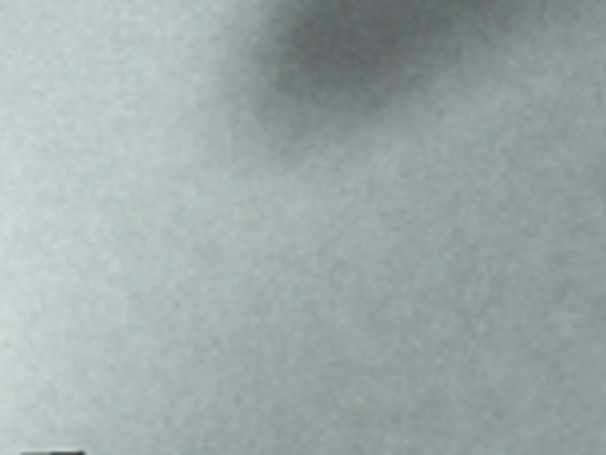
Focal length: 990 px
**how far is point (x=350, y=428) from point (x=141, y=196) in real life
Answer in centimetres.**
6 cm

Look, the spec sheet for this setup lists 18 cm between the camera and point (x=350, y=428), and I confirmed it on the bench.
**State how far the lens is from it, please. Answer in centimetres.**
18 cm

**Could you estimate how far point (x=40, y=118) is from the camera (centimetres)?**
15 cm

